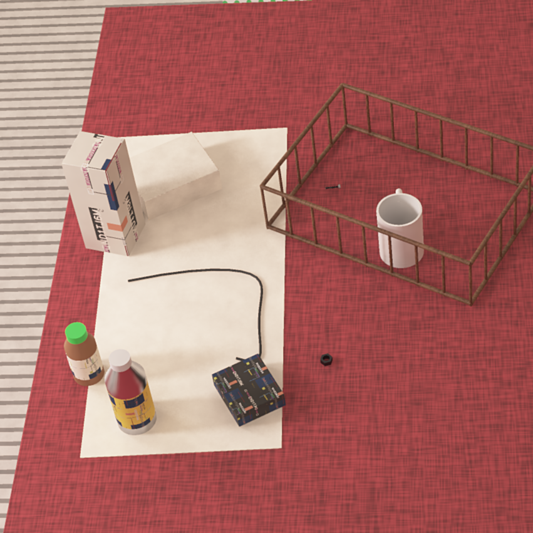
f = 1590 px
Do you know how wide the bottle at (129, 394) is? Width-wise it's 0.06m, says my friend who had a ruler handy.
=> 0.06m
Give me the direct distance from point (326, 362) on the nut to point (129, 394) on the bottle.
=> 0.32m
